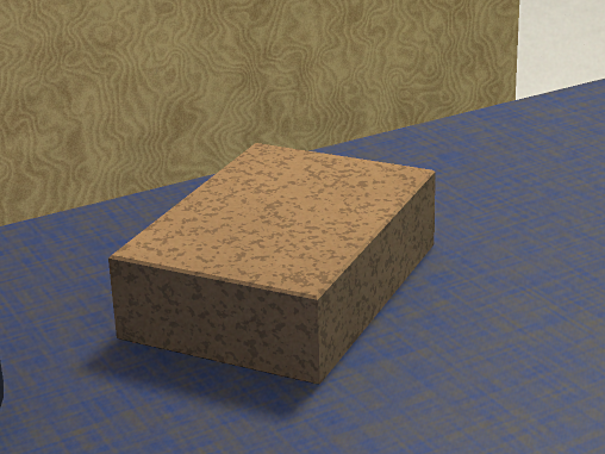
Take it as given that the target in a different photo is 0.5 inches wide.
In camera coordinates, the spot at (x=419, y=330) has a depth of 15.4 inches.
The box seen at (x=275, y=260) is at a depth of 14.7 inches.
